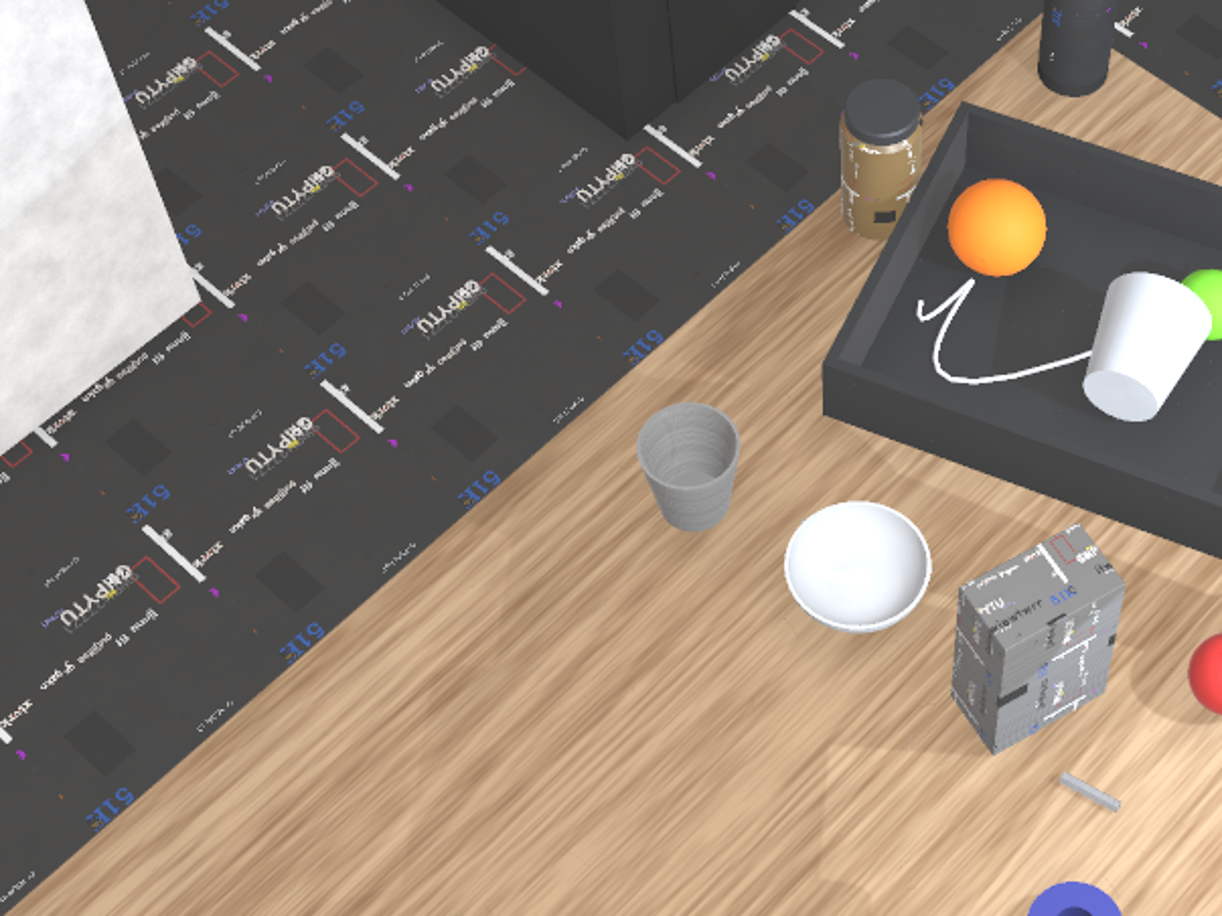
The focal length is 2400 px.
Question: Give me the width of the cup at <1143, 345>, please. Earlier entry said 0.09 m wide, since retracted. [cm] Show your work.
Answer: Depth ≈ 193.9 cm
Edge pixels: (1101, 321), (1183, 374)
Size in the image = √((1183 − 1101)² + (374 − 321)²) = 98 px
True size = depth × size in the image / focal length = 193.9 × 98 / 2400 = 7.9 cm
